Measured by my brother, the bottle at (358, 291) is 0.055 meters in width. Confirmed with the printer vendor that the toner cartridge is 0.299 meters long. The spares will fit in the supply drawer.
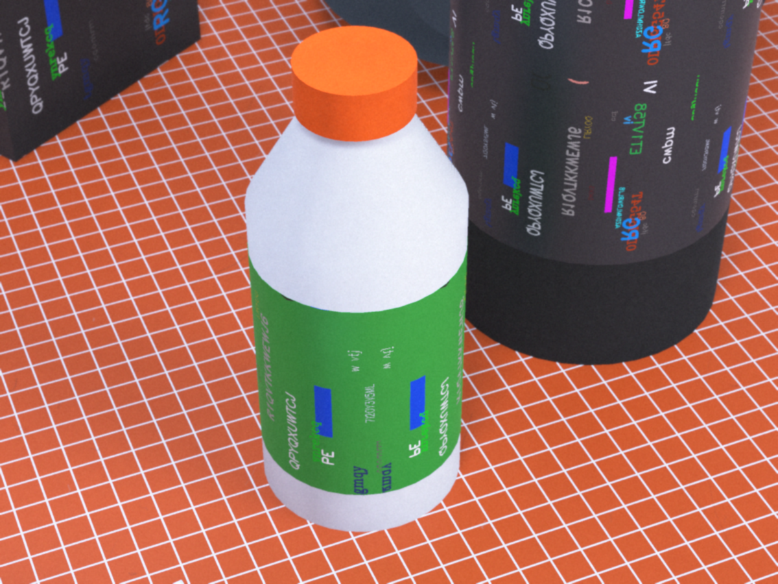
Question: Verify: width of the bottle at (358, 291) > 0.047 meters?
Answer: Yes.

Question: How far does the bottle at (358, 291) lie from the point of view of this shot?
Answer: 0.414 meters.

